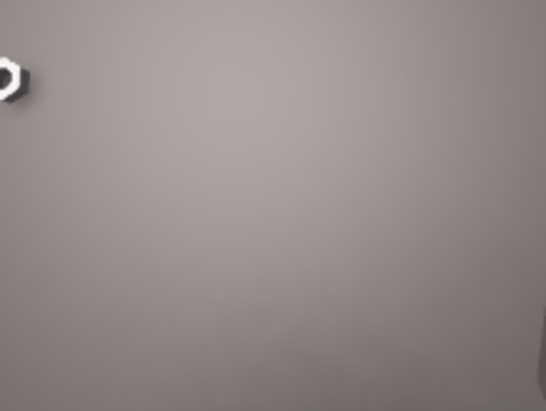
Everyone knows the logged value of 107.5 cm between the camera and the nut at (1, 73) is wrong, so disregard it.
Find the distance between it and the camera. Roughly 19.3 cm.
